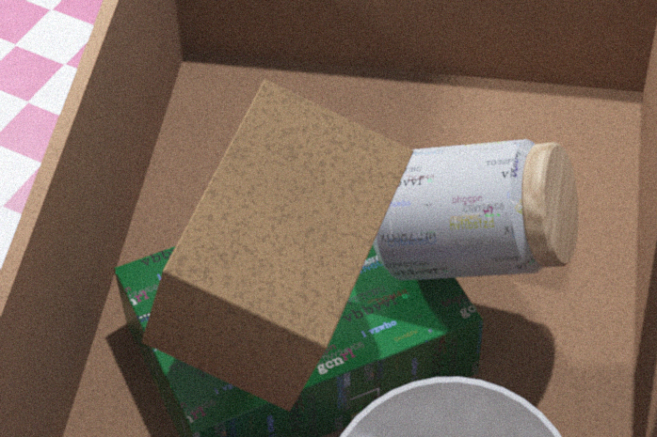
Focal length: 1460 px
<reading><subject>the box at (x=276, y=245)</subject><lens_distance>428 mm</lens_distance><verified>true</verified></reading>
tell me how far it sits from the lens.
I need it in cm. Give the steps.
Distance = 42.8 cm, as given
No estimate is needed, so the answer is 42.8 cm.
